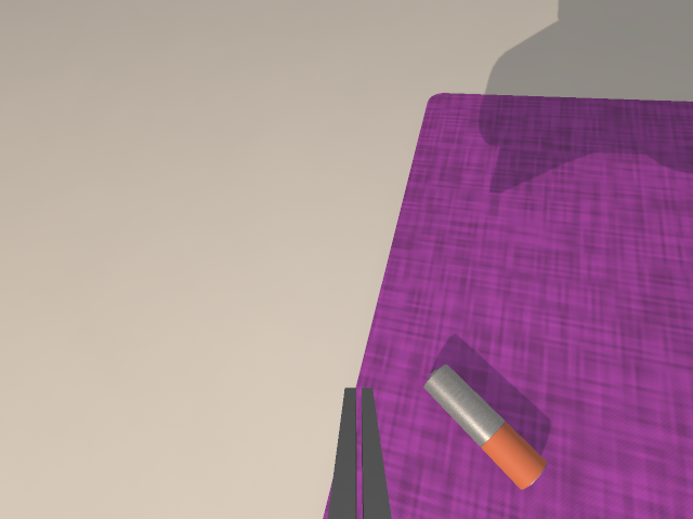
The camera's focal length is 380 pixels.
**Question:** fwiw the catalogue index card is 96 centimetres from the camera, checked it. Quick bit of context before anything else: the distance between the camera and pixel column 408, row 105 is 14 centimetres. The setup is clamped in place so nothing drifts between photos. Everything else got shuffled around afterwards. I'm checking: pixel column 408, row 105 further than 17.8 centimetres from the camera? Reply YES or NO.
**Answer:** NO.

